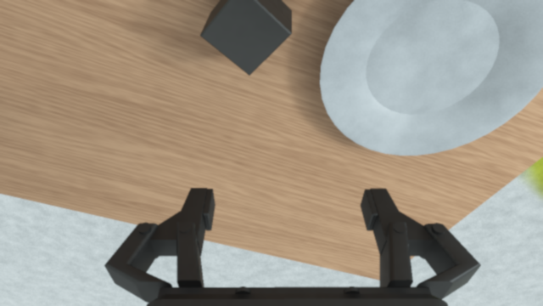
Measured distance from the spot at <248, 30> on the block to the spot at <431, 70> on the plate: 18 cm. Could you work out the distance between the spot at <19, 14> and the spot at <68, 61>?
approximately 5.1 cm

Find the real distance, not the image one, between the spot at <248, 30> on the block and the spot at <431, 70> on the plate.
18 cm

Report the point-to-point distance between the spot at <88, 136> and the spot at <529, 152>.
approximately 50.9 cm

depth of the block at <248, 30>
approximately 25 cm

